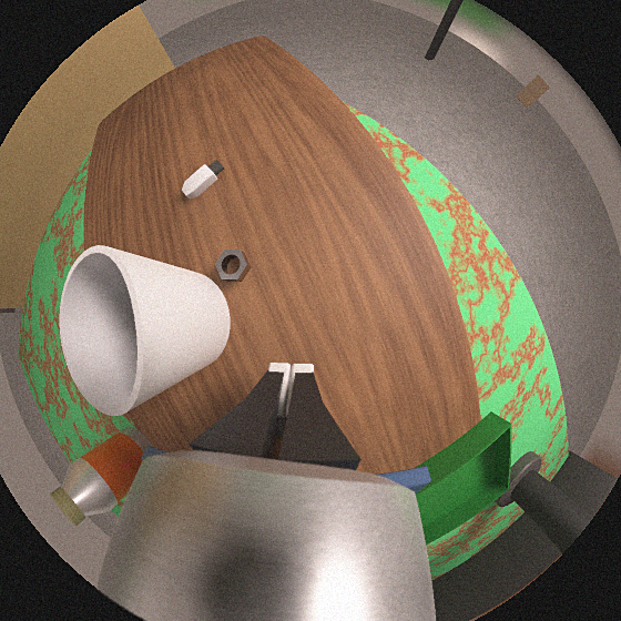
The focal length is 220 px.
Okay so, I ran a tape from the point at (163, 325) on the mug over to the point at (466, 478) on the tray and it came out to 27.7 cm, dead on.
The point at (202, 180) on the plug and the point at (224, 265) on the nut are 6.8 cm apart.
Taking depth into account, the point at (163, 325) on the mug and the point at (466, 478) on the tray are 27.7 cm apart.
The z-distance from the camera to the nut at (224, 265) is 12.9 cm.
